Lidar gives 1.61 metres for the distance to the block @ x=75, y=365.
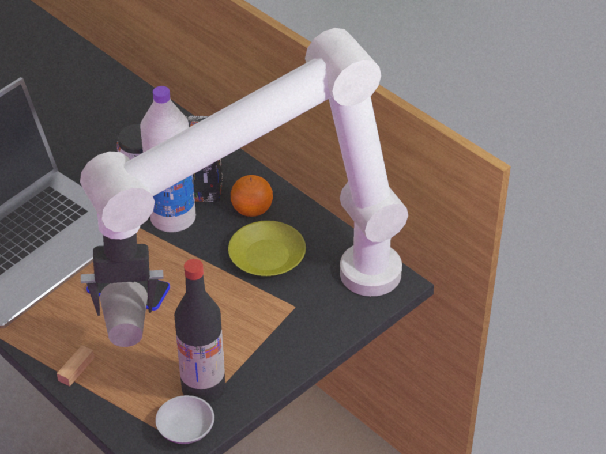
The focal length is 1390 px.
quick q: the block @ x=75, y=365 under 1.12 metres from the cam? No.
